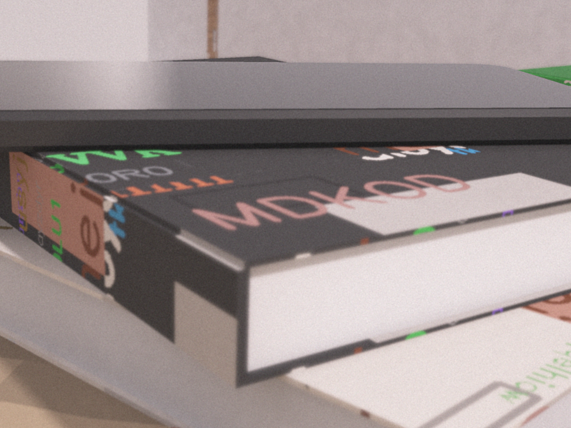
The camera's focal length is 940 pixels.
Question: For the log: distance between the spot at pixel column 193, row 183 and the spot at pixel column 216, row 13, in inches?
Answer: 138.2 inches.

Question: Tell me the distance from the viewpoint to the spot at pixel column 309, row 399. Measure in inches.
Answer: 5.3 inches.

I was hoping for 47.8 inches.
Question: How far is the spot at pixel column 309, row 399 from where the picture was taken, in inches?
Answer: 5.3 inches.

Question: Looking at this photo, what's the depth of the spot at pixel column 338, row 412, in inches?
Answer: 5.2 inches.

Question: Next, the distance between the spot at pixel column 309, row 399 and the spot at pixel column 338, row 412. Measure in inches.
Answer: 0.2 inches.

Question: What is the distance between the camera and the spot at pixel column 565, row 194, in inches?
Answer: 6.6 inches.

